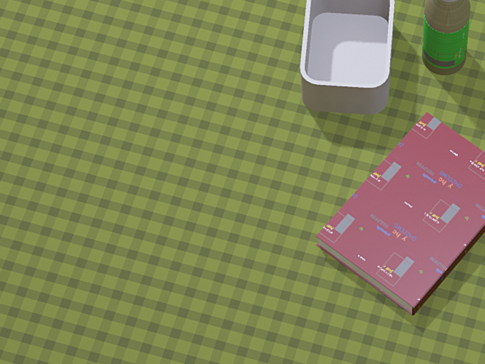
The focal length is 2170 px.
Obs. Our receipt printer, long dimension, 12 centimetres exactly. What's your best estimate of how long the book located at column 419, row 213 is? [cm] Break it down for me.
Distance ≈ 223.9 cm
Opposite edges: (362, 278), (475, 146)
Apparent span = √((475 − 362)² + (278 − 146)²) = 174 px
Actual span = distance × apparent span ÷ focal length = 223.9 × 174 ÷ 2170 = 18.0 cm
